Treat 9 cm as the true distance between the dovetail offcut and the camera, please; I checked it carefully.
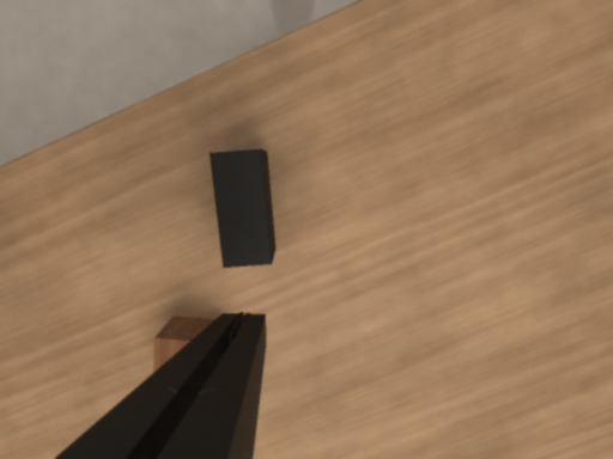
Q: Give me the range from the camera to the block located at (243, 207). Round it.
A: 19 cm
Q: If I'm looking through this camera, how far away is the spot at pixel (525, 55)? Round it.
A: 22 cm
